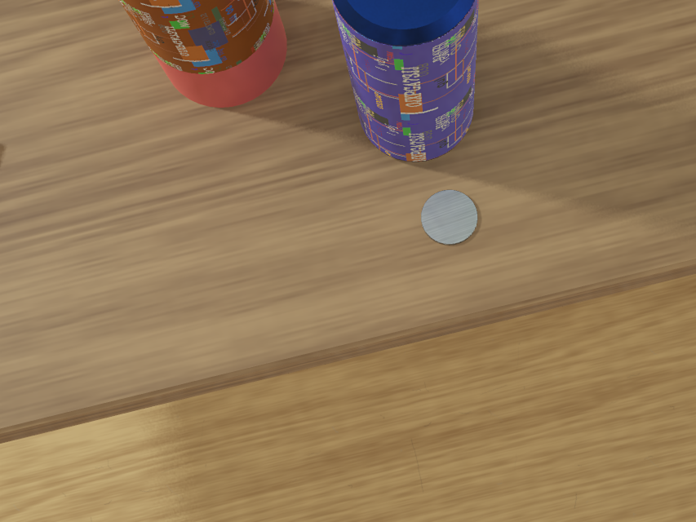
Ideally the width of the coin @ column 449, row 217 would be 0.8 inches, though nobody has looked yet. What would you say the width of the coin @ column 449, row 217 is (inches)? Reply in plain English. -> The width of the coin @ column 449, row 217 is 1 inch.
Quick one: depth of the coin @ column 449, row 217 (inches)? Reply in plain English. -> Relative to the camera, the coin @ column 449, row 217 sits at a depth of 19.7 inches.
